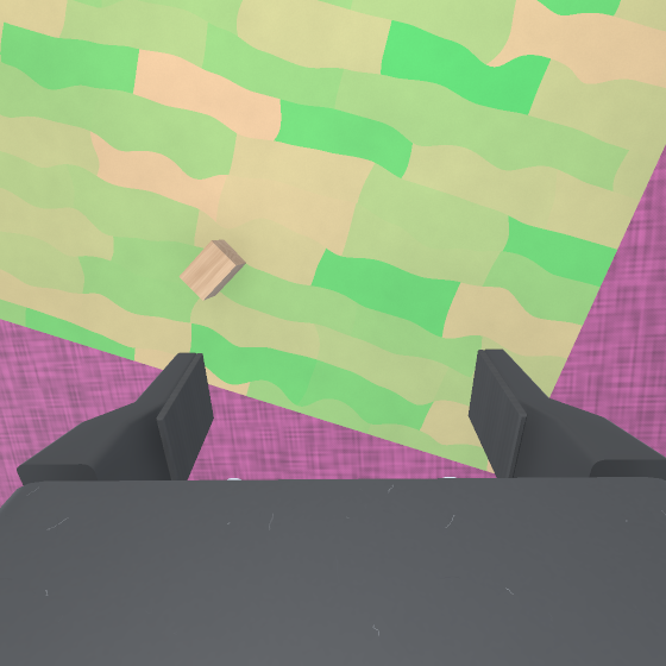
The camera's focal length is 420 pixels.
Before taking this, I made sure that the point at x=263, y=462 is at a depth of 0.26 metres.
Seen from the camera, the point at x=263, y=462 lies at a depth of 0.26 metres.
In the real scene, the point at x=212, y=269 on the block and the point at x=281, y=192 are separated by 0.05 metres, point to point.
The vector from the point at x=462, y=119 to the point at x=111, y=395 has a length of 0.25 metres.
